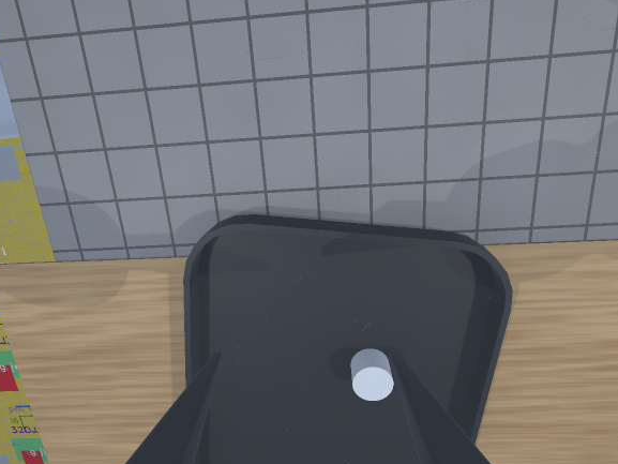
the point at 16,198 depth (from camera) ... 1.09m.
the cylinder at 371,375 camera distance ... 0.27m.
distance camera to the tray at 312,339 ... 0.29m.
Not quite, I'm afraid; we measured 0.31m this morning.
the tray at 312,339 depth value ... 0.31m.
